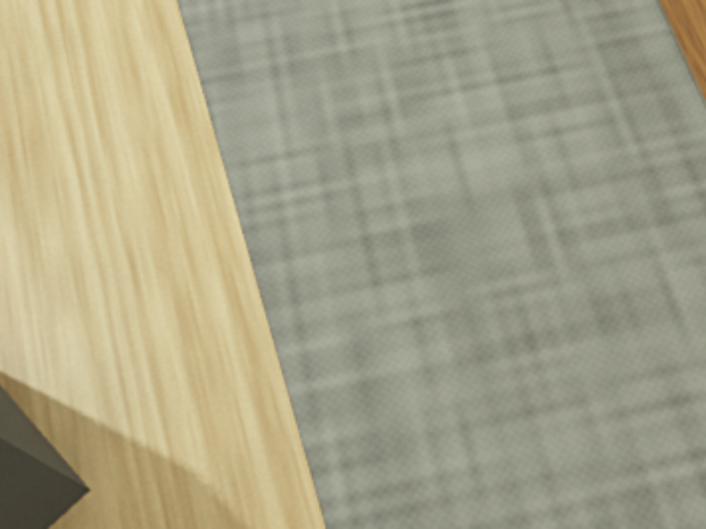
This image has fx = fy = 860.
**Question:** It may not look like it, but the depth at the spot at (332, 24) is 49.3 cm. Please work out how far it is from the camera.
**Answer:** 49.3 cm.

